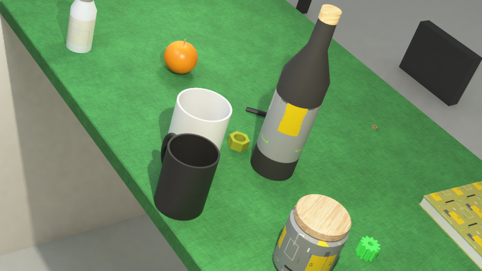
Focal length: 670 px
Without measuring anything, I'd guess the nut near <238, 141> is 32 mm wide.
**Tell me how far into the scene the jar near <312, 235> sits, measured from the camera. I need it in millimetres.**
888 mm

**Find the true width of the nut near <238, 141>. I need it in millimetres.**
36 mm

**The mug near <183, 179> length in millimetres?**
127 mm

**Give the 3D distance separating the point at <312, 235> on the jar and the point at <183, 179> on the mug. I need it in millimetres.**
194 mm

